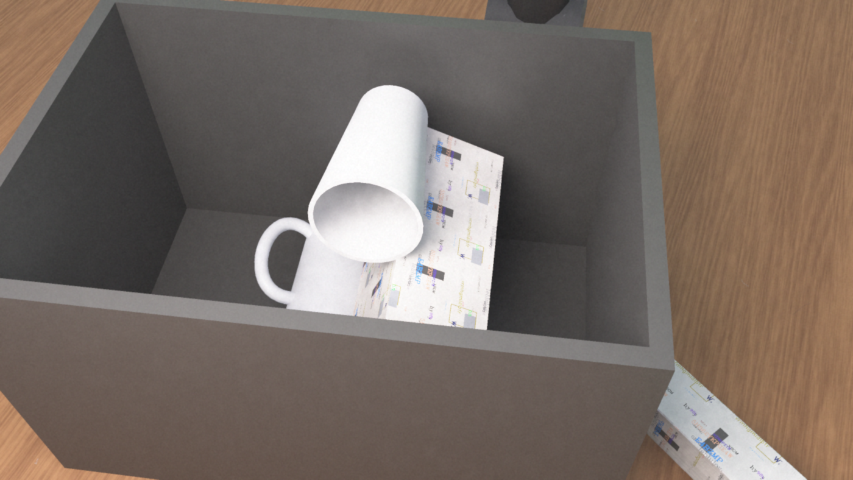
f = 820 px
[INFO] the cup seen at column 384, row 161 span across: 62 millimetres
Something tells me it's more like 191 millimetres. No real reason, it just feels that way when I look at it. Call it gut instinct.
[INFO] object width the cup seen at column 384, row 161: 62 millimetres
